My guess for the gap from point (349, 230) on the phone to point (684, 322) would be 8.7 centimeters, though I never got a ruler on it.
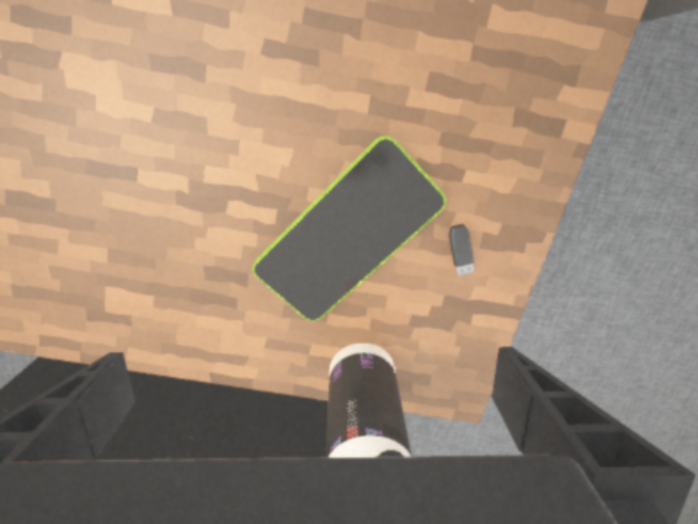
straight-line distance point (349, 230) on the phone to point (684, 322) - 150.3 centimeters
